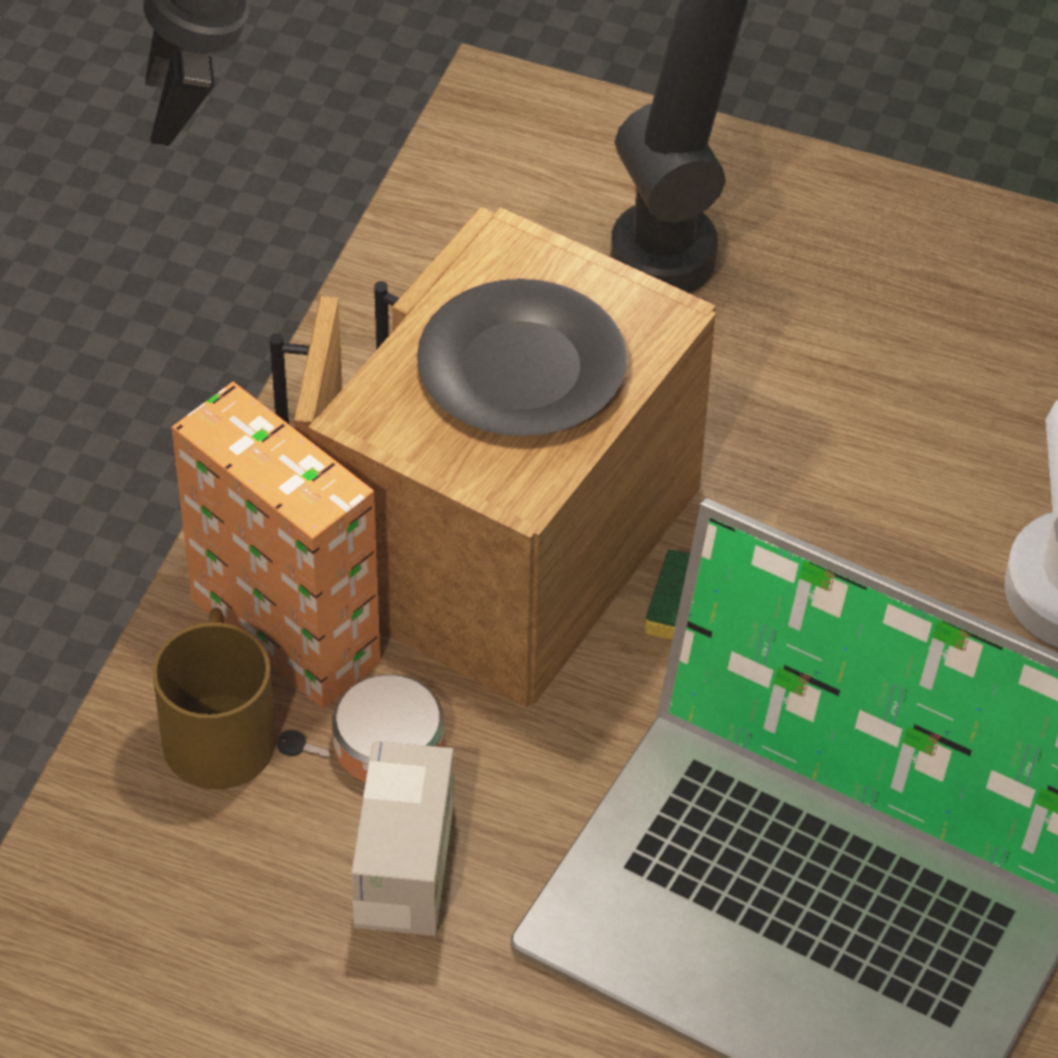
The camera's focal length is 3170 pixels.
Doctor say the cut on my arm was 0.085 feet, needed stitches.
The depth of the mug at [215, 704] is 8 feet.
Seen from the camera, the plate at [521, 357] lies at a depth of 7.8 feet.
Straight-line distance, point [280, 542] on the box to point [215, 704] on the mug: 0.6 feet.
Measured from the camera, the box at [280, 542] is 7.6 feet away.
